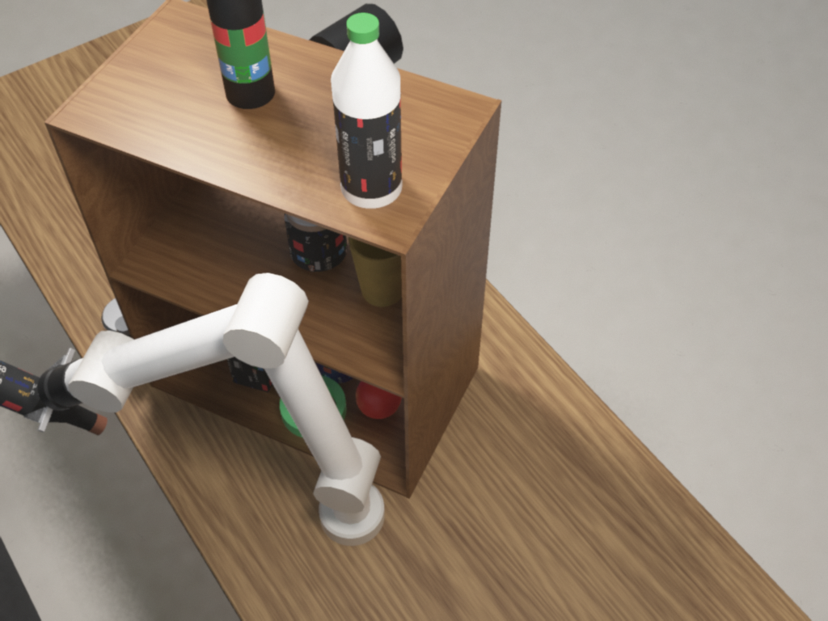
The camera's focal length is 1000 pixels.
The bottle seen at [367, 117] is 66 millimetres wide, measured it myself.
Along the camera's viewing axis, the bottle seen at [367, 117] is 983 millimetres out.
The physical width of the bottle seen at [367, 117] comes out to 66 millimetres.
